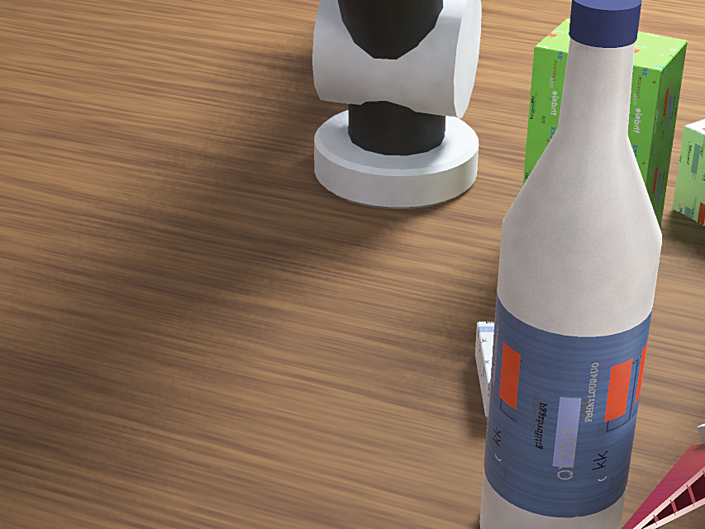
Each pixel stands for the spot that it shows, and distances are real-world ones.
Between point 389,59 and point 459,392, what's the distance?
288 mm

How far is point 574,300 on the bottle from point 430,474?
197 mm

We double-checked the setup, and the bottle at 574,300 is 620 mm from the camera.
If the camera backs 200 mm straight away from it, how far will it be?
820 mm

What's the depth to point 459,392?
848 mm

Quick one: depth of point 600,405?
651 mm

